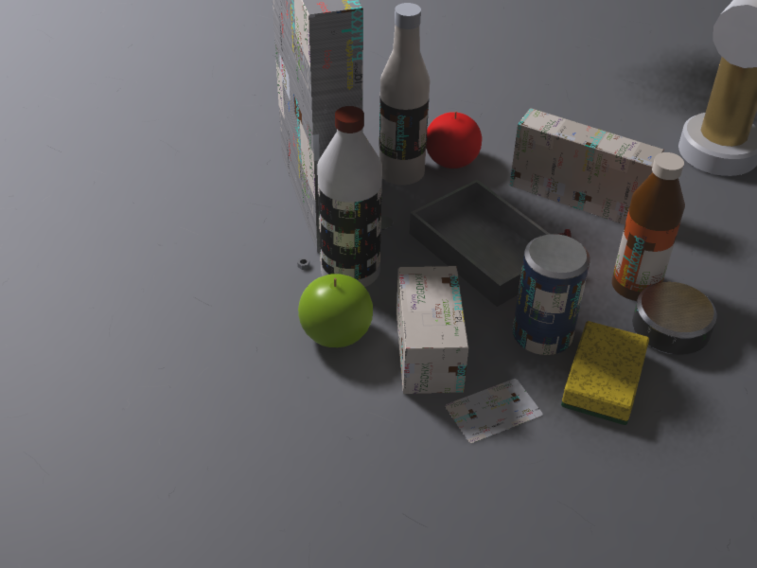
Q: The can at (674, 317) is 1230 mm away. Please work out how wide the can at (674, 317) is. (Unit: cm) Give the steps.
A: Depth = 123.0 cm (given)
Opposite edges: (636, 305), (711, 330)
Size in pixels = sqrt((711 - 636)**2 + (330 - 305)**2) = 79 px
Focal length ~ 1000 px
Actual size = depth * size in pixels / focal length = 123.0 * 79 / 1000 = 9.7 cm
